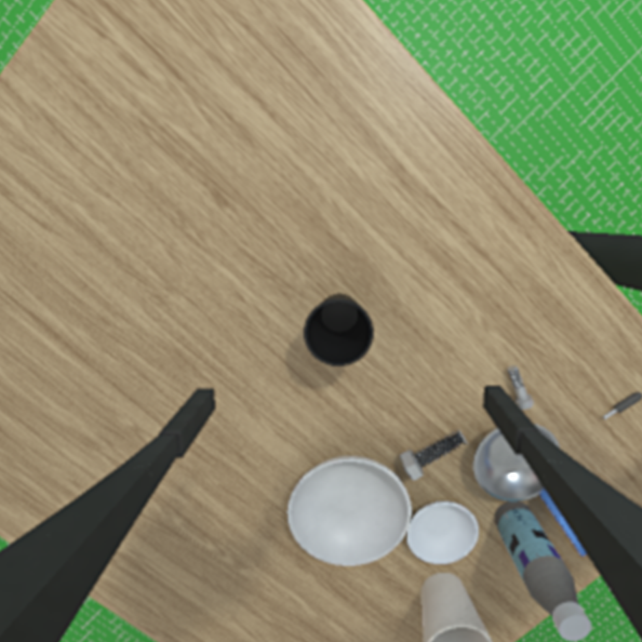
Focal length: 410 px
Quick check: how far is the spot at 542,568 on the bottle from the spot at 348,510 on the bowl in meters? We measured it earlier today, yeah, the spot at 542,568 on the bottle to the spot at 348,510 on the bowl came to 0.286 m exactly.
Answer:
0.286 m
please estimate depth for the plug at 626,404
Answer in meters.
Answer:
0.587 m
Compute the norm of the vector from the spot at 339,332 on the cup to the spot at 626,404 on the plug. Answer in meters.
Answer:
0.453 m
